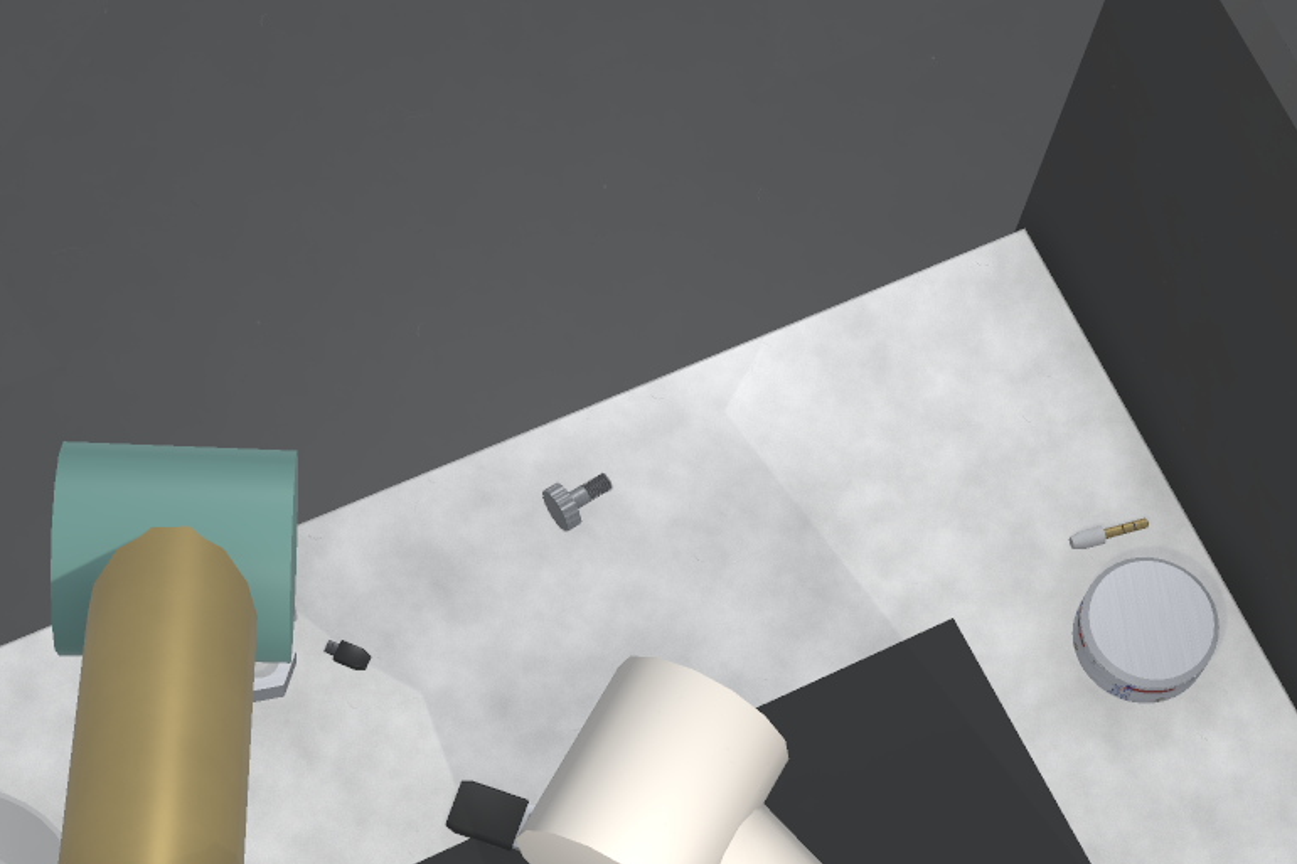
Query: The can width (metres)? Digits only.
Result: 0.08
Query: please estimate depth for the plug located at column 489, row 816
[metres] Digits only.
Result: 2.06
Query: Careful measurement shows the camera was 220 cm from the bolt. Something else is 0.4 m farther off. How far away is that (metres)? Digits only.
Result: 2.6
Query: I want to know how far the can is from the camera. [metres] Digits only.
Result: 2.2
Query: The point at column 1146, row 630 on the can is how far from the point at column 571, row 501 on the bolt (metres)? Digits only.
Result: 0.37
